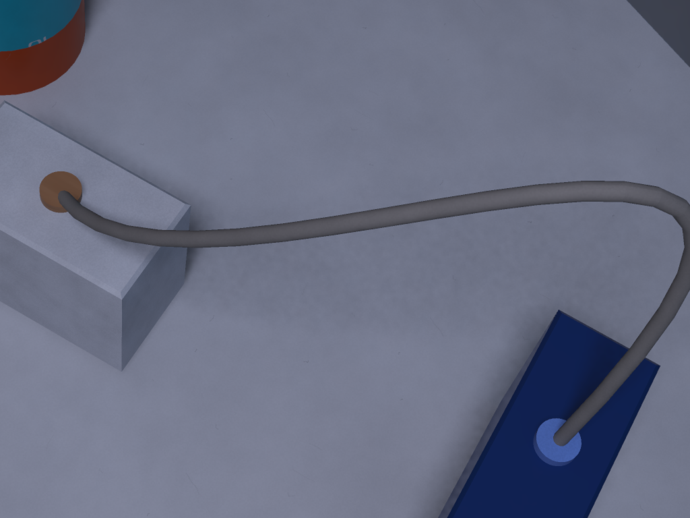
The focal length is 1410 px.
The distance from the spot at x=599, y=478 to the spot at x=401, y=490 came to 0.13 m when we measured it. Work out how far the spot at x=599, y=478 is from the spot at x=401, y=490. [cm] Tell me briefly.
13 centimeters
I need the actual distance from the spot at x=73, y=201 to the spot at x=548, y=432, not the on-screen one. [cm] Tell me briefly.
I get 22.7 centimeters.
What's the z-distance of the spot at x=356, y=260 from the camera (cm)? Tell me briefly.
Depth: 73.5 centimeters.
